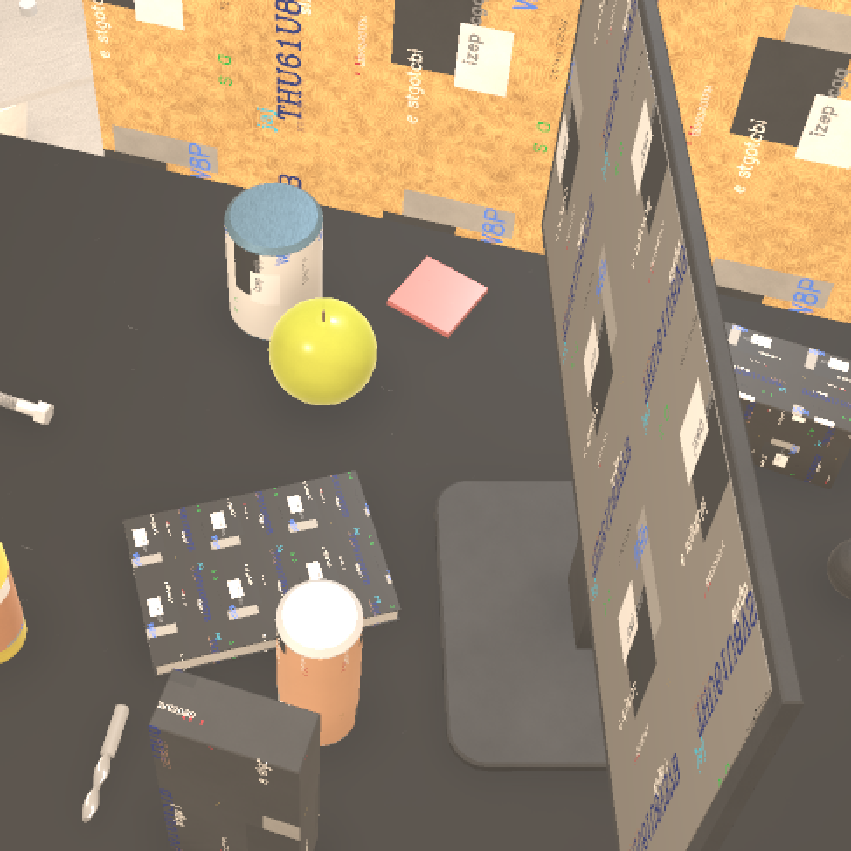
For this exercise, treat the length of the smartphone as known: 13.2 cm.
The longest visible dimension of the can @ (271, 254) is 11 cm.
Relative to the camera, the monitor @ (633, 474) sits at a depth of 82 cm.
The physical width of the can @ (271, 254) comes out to 7.1 cm.
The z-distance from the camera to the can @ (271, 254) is 113.9 cm.
